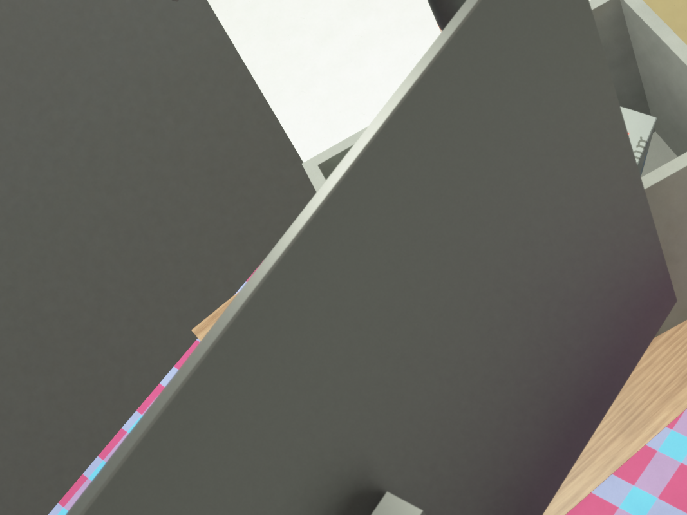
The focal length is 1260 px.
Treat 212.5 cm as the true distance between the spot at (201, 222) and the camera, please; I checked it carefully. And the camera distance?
212.5 cm
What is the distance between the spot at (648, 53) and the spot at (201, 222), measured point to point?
around 95.9 cm
